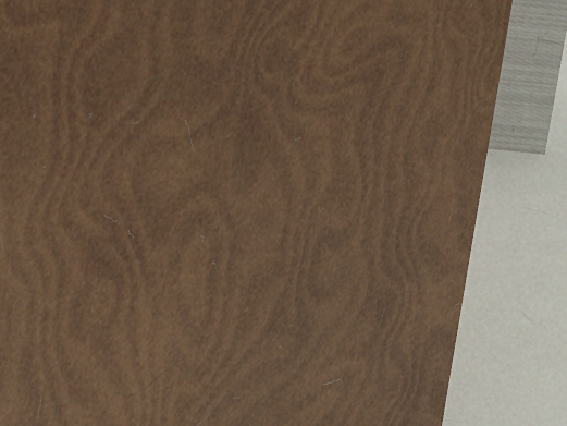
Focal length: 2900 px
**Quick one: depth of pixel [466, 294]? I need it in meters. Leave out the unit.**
0.637

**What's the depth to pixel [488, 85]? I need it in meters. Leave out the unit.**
0.52

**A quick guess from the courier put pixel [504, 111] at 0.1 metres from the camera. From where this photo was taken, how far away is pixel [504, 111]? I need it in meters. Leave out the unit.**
0.709

